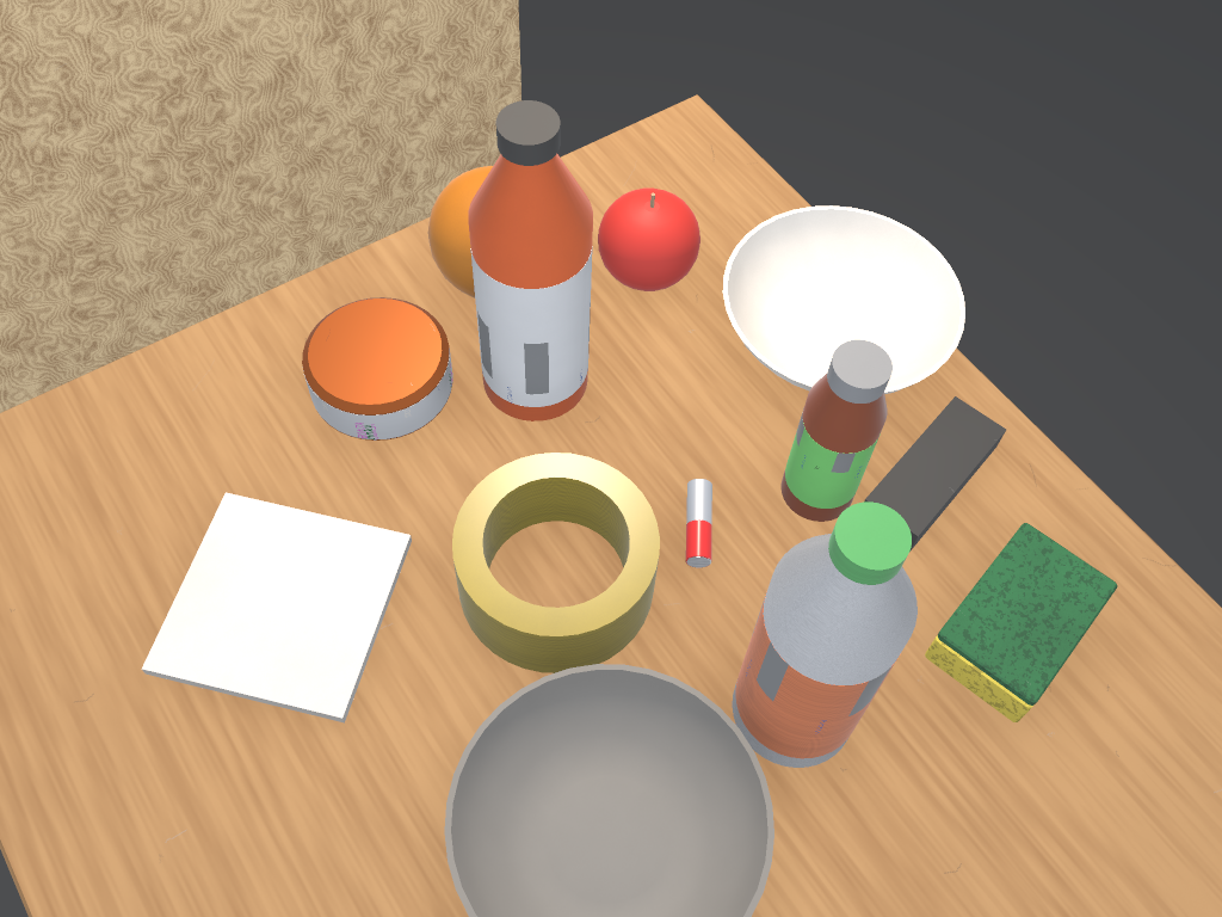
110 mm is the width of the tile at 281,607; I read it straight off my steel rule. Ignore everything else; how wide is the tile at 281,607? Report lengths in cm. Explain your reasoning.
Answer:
Actual size = 11.0 cm (from the question)
So the width is 11.0 cm.
